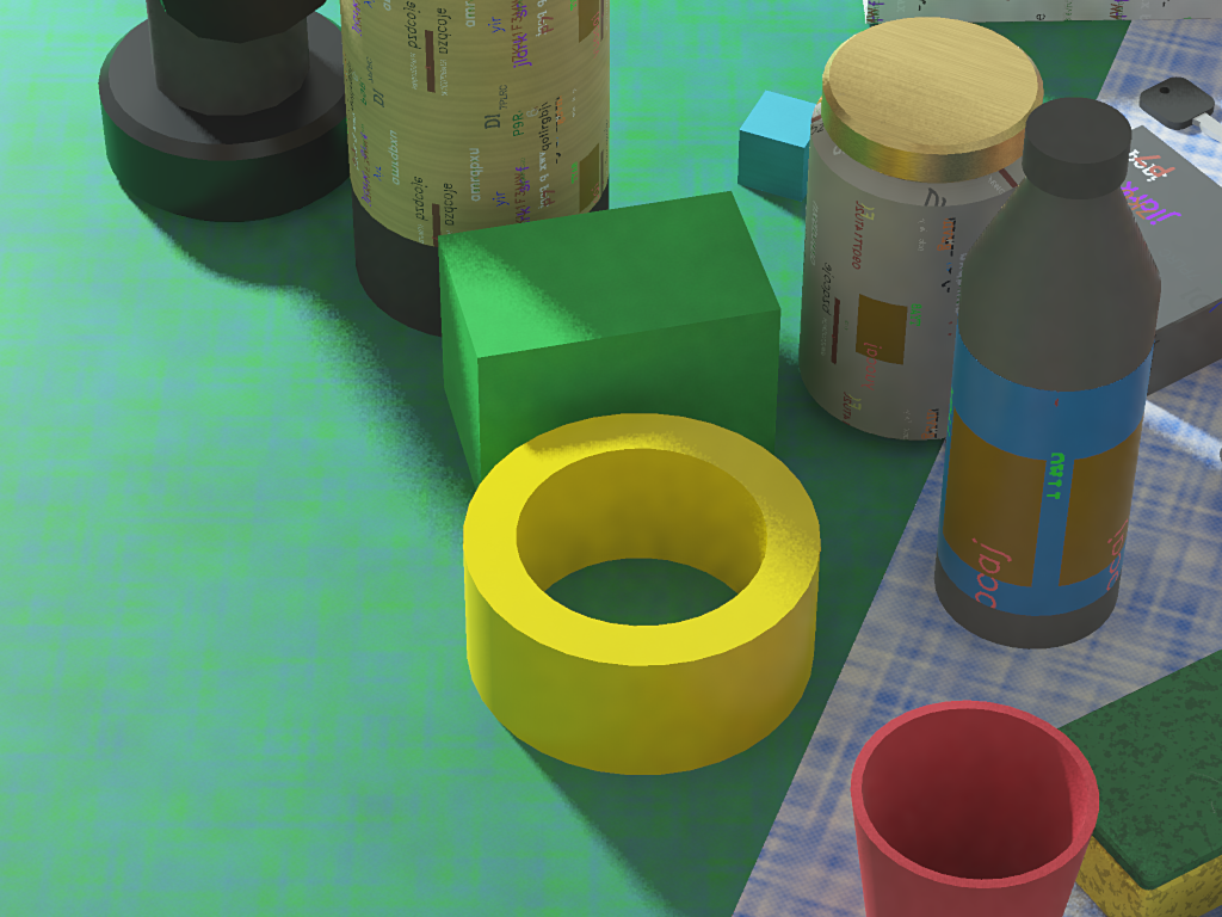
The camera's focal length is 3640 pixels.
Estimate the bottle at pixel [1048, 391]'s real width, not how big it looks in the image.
approx. 0.057 m
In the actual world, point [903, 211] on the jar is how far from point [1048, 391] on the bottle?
approx. 0.096 m
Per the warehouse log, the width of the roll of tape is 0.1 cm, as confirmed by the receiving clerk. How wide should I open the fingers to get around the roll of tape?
That 0.1 cm doesn't fit this picture. I'd estimate 0.105 m.
